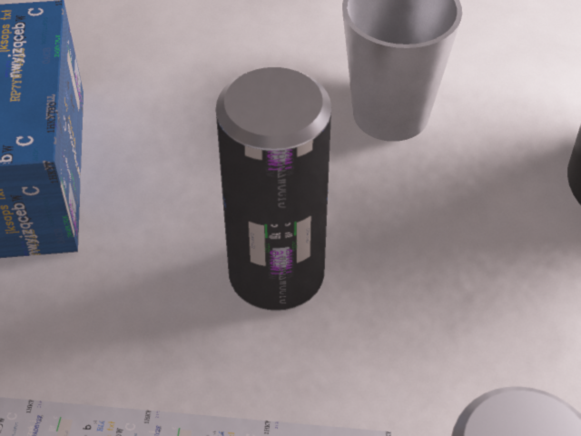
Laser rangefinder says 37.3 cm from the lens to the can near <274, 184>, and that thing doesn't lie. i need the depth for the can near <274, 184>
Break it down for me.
Depth ≈ 37.3 cm (your figure)
So the depth is 37.3 cm.
